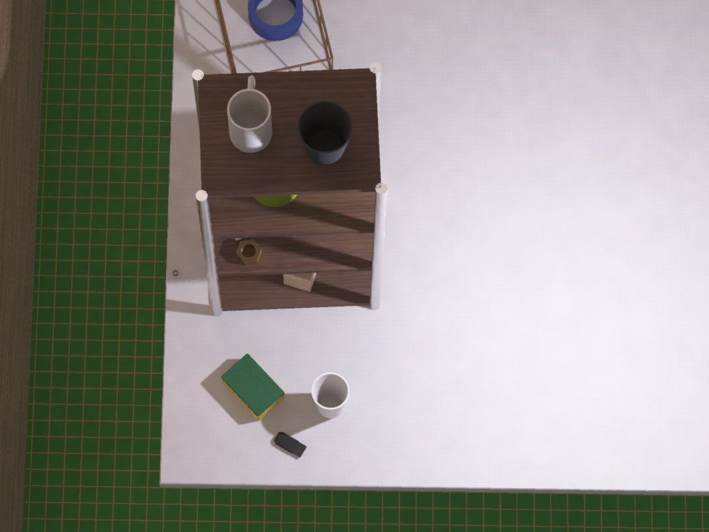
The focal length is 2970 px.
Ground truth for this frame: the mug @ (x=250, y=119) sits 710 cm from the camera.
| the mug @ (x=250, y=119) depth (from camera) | 710 cm |
